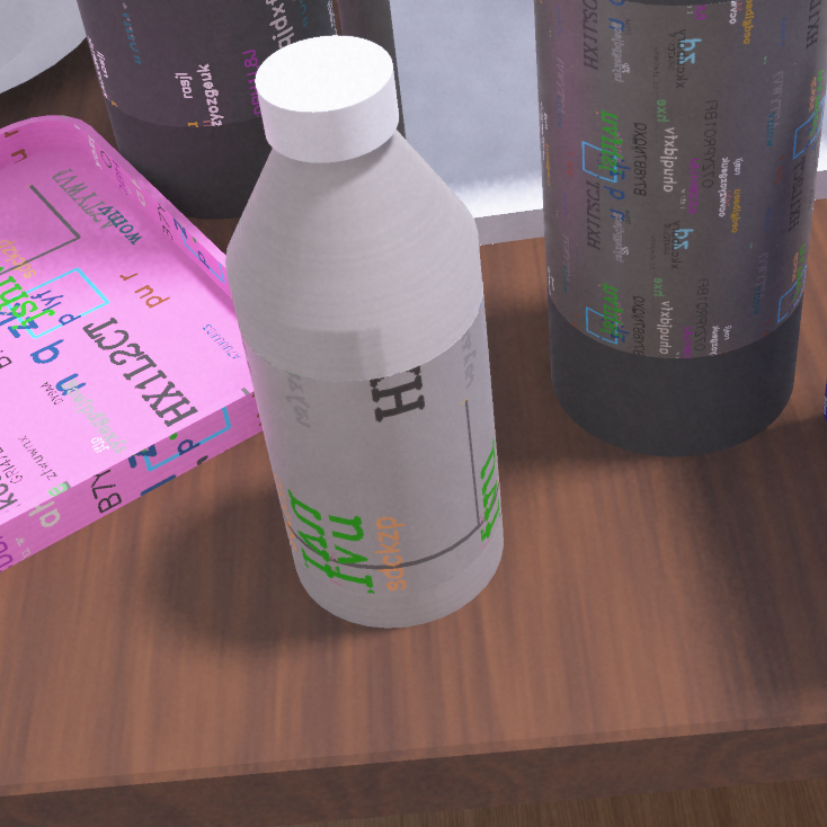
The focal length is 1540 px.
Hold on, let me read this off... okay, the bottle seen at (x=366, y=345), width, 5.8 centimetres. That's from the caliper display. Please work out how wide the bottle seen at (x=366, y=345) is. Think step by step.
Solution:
Real size = 5.8 cm (your figure)
No estimate is needed, so the answer is 5.8 cm.
